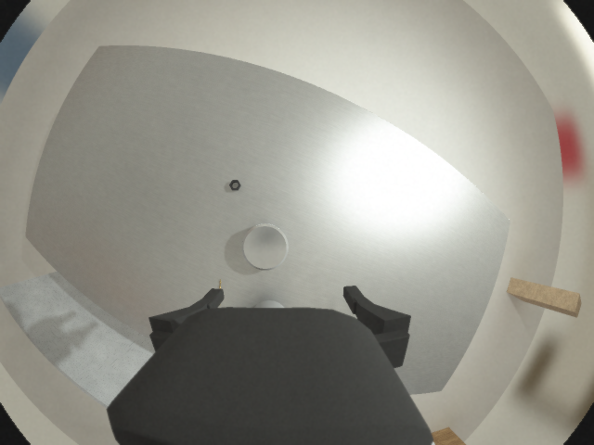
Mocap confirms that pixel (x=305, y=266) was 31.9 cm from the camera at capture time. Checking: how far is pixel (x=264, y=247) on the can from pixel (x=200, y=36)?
Straight line: 110.6 cm.

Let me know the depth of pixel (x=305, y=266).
31.9 cm.

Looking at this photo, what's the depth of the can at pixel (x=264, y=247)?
Depth: 28.4 cm.

